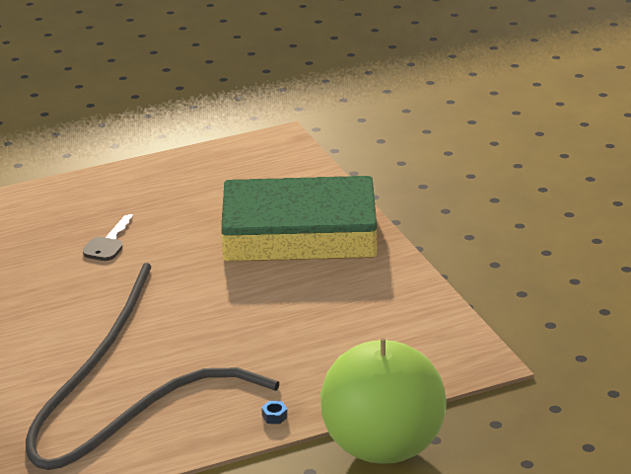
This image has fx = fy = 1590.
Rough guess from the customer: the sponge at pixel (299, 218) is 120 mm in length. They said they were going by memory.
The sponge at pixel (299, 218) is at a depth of 1044 mm.
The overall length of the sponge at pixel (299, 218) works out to 101 mm.
